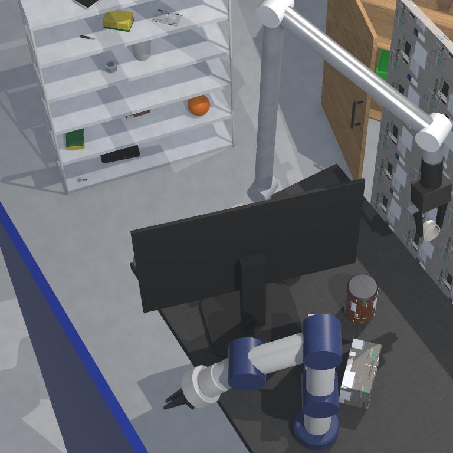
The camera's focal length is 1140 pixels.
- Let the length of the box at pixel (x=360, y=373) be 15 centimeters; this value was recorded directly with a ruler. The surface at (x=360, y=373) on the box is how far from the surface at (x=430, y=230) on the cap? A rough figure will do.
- 36 centimeters
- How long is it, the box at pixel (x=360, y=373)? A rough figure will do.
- 15 centimeters
